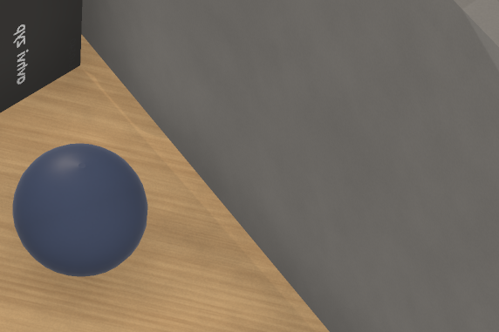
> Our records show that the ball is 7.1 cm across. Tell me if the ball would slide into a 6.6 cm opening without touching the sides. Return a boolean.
false
